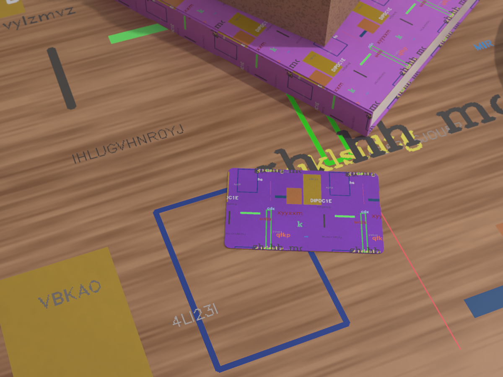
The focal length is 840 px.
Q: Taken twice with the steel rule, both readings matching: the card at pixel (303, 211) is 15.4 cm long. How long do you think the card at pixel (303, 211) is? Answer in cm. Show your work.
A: Actual size ~ 15.4 cm (as stated)
So the length is 15.4 cm.
